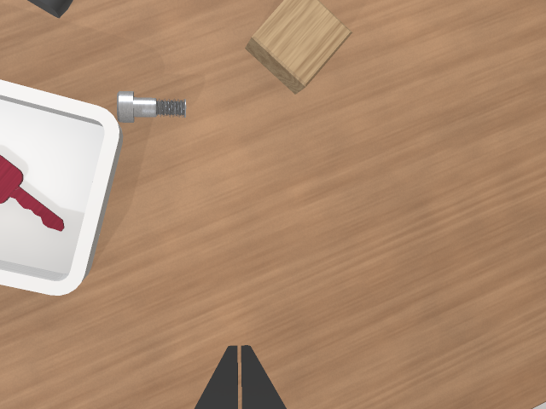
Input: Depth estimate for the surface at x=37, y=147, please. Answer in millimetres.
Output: 263 millimetres
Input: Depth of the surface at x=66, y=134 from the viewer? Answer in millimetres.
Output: 266 millimetres
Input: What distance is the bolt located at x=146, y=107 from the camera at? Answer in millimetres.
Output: 265 millimetres
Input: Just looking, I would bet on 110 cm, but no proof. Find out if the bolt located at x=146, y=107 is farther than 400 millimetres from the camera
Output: nope
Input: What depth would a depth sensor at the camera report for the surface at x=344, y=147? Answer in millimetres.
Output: 299 millimetres
